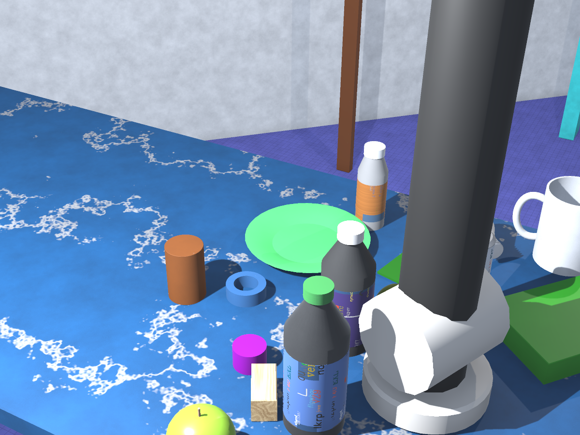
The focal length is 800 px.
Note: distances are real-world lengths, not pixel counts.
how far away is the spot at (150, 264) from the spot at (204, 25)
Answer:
About 2.172 m
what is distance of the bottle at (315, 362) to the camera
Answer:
About 0.78 m
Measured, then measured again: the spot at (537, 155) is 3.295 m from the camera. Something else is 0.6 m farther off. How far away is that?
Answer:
3.895 m
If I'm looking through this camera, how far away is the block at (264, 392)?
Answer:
About 0.855 m
